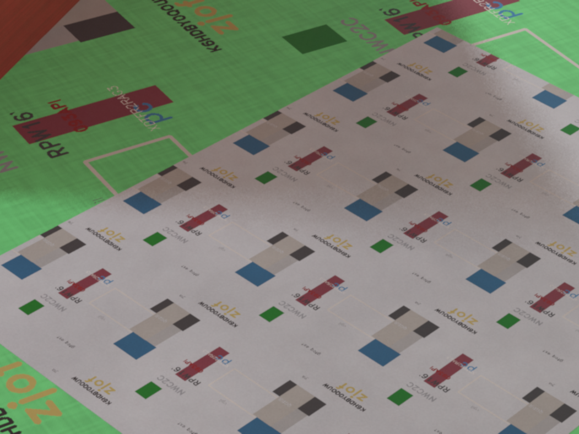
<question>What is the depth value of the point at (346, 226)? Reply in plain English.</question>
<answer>Depth: 29 in.</answer>
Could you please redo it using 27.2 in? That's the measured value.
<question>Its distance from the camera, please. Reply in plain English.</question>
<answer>From what you told me, 27.2 in.</answer>
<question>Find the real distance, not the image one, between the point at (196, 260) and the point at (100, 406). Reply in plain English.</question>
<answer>3.4 in</answer>
